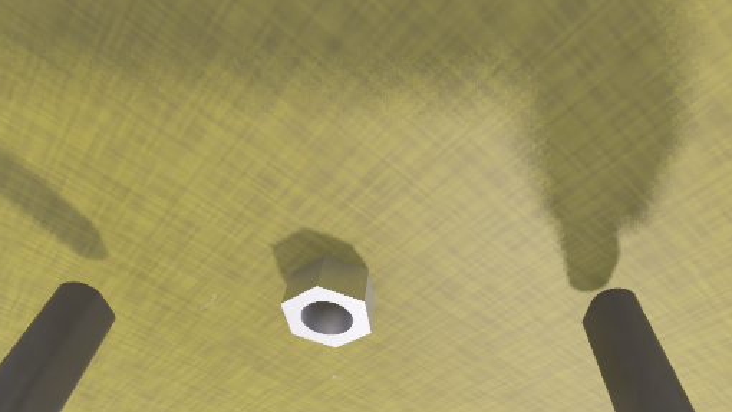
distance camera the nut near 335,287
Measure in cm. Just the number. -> 9.7
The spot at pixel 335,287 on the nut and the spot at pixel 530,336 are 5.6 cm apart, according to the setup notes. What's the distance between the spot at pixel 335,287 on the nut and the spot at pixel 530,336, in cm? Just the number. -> 5.6
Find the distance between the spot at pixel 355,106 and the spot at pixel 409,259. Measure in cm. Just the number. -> 3.9
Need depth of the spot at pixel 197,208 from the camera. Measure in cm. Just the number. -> 9.8
